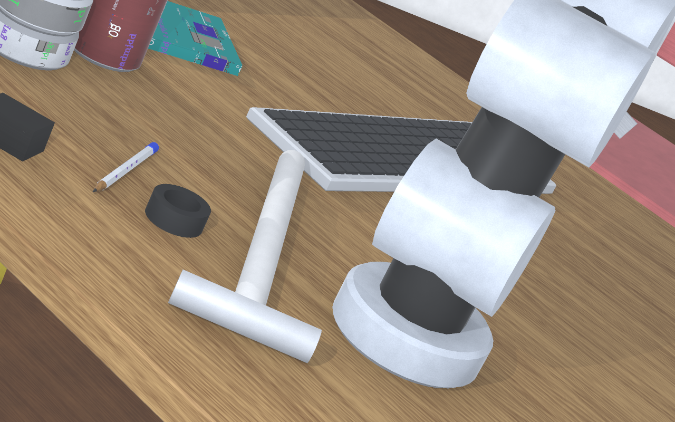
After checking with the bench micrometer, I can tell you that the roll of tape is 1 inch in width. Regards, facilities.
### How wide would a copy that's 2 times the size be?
2 inches

